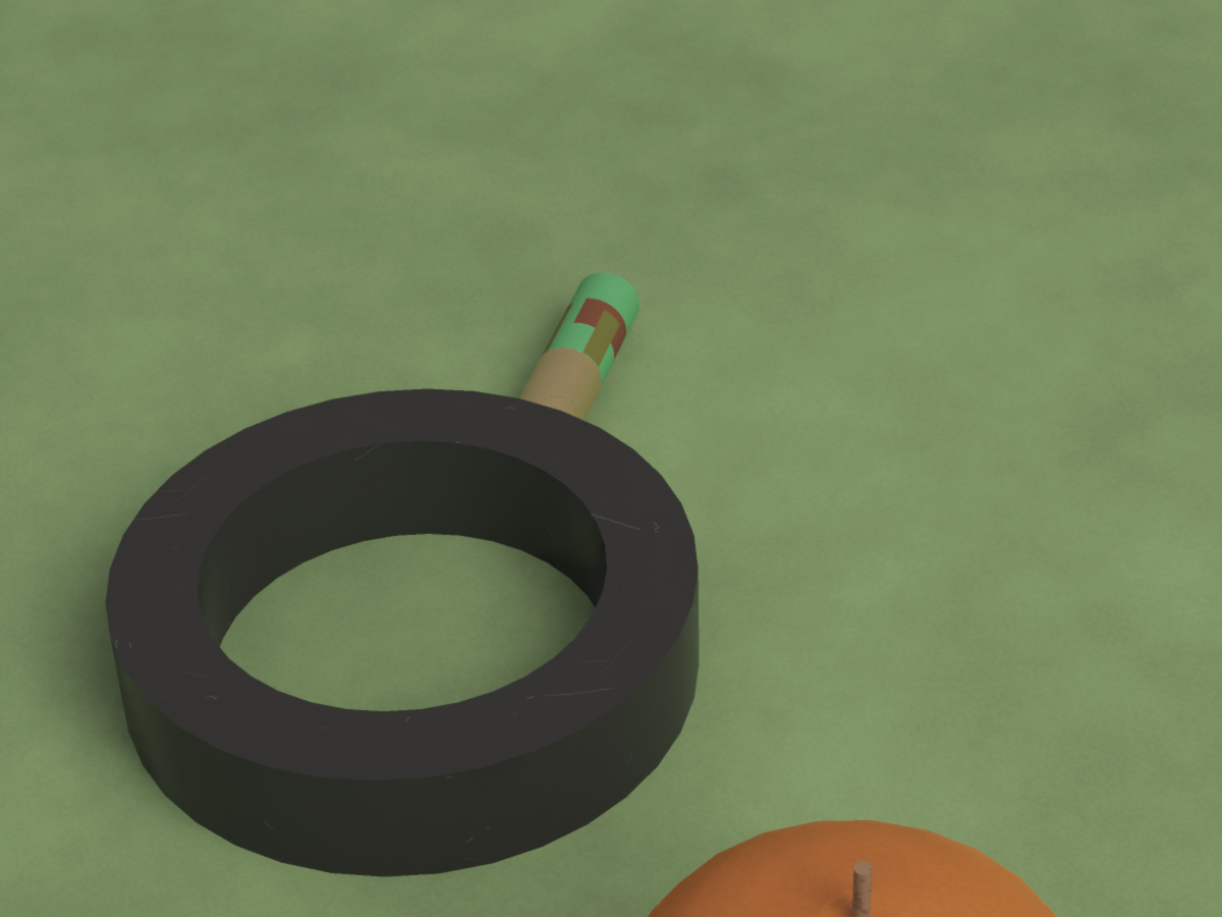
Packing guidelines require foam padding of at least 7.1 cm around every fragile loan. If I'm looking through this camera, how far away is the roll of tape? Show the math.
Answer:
Actual size: about 10.6 cm
Opposite edges: (119, 679), (698, 585)
Size in pixels = sqrt((698 - 119)^2 + (679 - 585)^2) = 587 px
Focal length: about 2750 px
Distance from the camera = focal length * actual size / size in pixels = 2750 * 10.6 / 587 = 49.7 cm
